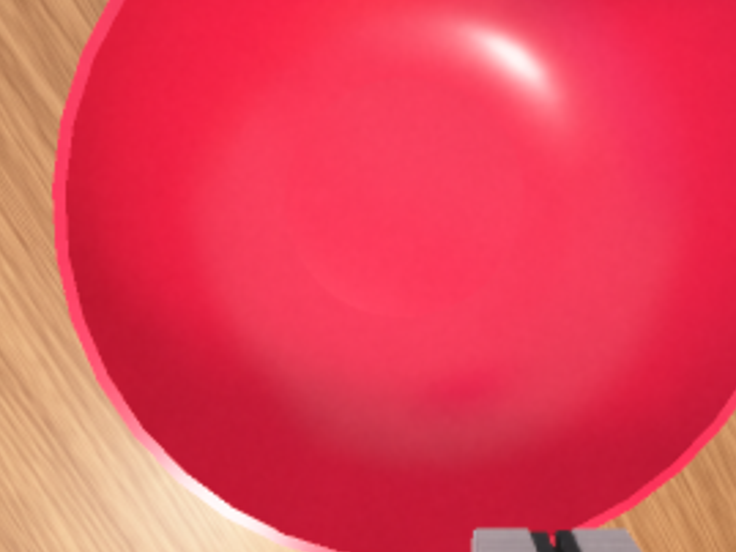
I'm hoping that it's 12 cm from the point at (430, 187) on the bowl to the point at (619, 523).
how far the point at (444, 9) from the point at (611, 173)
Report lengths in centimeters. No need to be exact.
7 cm
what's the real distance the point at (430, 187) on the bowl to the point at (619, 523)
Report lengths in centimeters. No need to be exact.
14 cm
